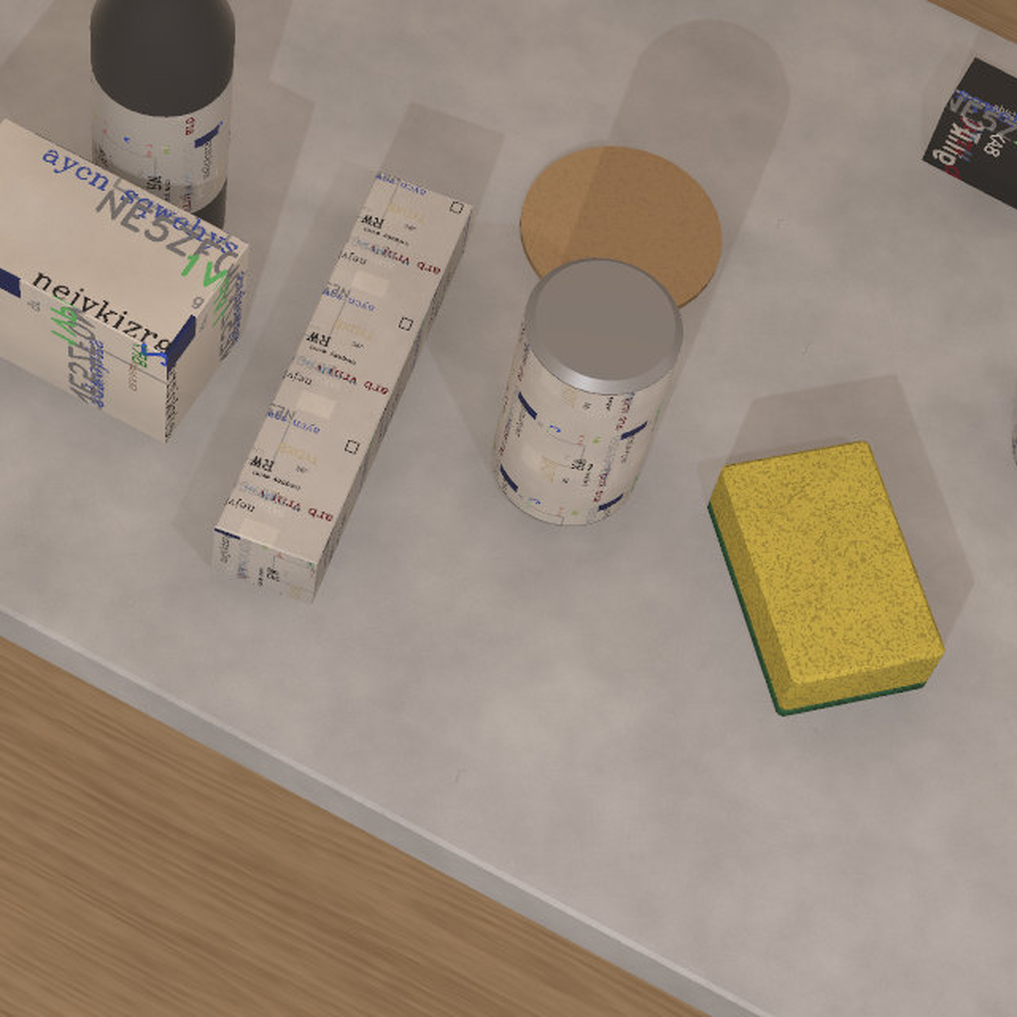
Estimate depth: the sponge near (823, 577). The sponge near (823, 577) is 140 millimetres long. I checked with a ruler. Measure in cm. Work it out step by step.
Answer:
True size = 14.0 cm (as stated)
Opposite edges: (784, 455), (866, 697)
Apparent size = √((866 − 784)² + (697 − 455)²) = 256 px
Focal length ≈ 2720 px
Distance from the camera = focal length × true size ÷ apparent size = 2720 × 14.0 ÷ 256 = 148.8 cm
